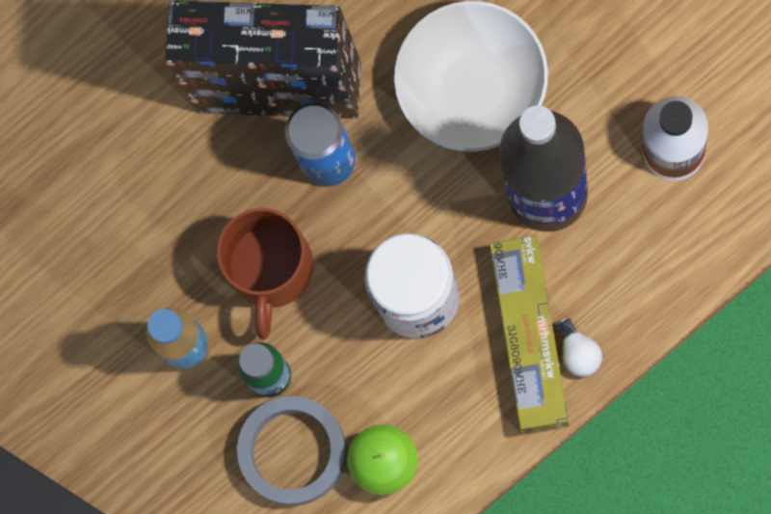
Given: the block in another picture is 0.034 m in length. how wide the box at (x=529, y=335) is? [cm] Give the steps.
Distance: about 274.1 cm
Edges: (506, 338), (552, 330)
Size in the image = sqrt((552 - 506)^2 + (338 - 330)^2) = 47 px
Focal length: about 2930 px
Physical size = distance * size in the image / focal length = 274.1 * 47 / 2930 = 4.4 cm
